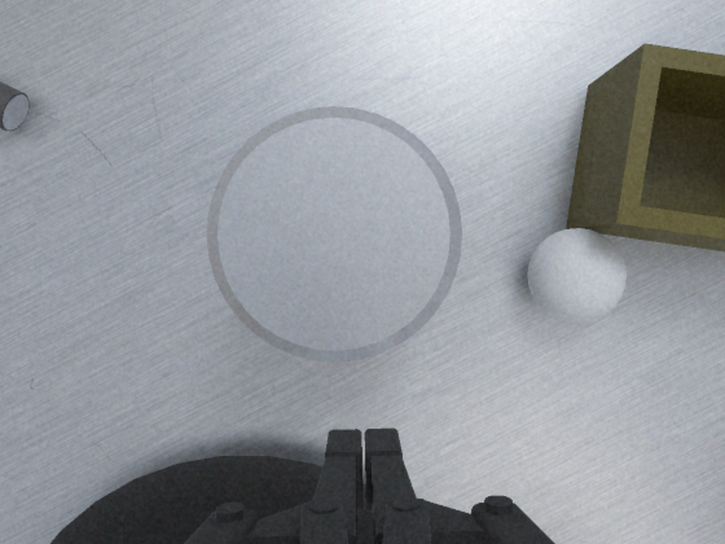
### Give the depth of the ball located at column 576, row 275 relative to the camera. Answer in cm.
About 25.6 cm

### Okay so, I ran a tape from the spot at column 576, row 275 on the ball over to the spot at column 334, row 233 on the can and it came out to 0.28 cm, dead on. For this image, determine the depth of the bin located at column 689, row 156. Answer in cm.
About 29 cm

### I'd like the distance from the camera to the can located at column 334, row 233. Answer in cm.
About 18.6 cm

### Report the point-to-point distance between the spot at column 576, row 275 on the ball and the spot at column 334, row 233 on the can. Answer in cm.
It looks closer to 11.7 cm, so I'd double-check that 0.28 cm.

